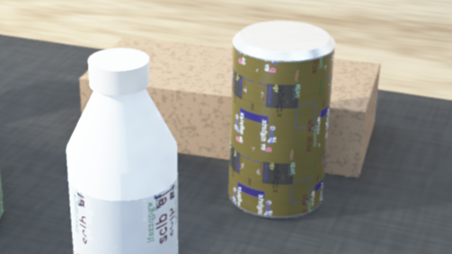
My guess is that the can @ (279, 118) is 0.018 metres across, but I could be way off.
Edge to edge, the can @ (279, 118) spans 0.064 metres.
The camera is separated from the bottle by 0.462 metres.
